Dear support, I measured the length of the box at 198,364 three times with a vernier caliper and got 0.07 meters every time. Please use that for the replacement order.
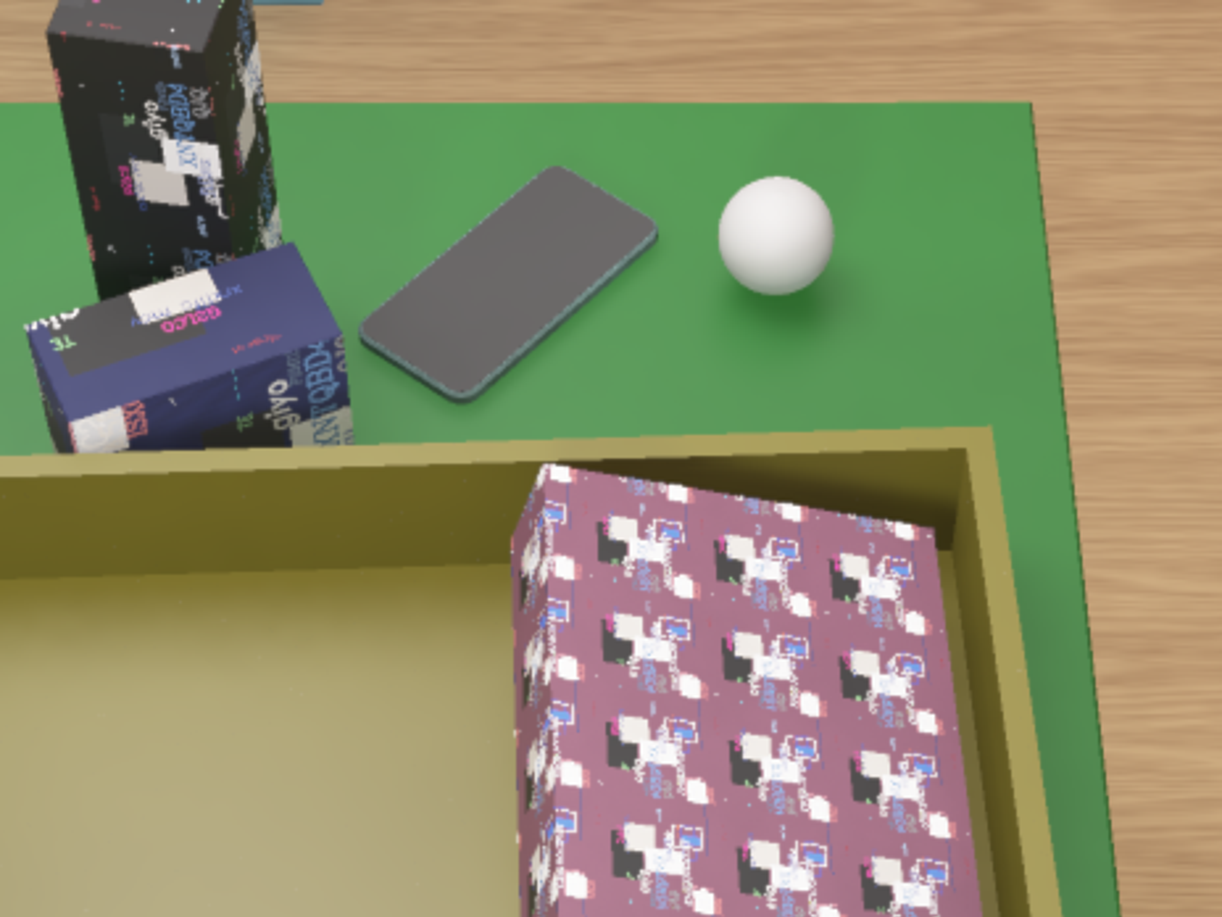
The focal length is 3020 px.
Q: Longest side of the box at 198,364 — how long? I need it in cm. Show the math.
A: True size ≈ 7.0 cm, as given
Answer: 7.0 cm
